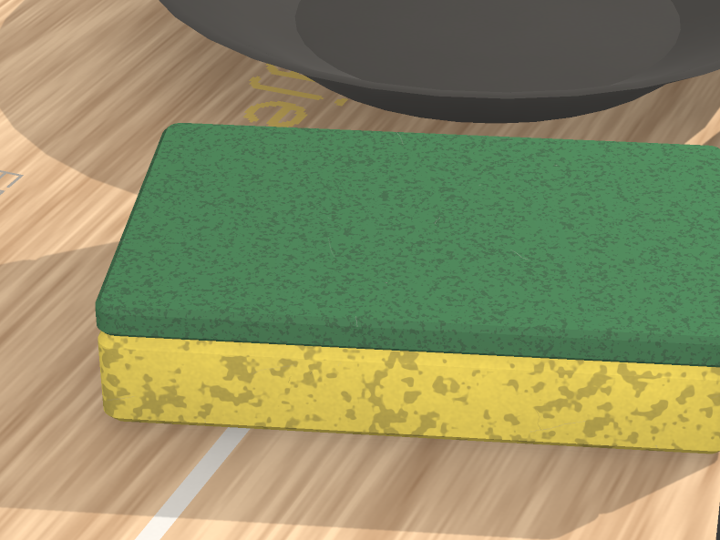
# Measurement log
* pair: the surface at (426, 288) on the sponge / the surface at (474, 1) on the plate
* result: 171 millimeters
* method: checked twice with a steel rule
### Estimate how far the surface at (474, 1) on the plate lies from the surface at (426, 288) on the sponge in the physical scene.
171 millimeters

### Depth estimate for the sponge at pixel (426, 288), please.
370 millimeters

